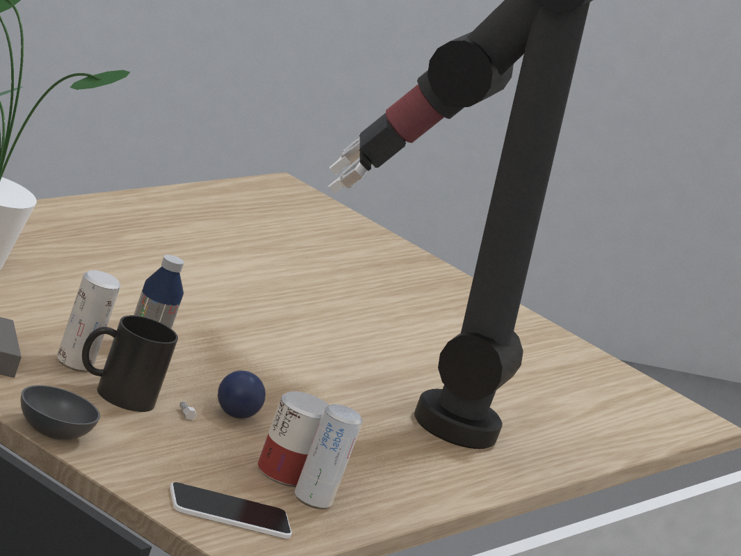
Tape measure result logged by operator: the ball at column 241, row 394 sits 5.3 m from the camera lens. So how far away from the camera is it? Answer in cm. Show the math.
Distance = 530.0 cm (from the question)
There's nothing to calculate: the depth is 530.0 cm.
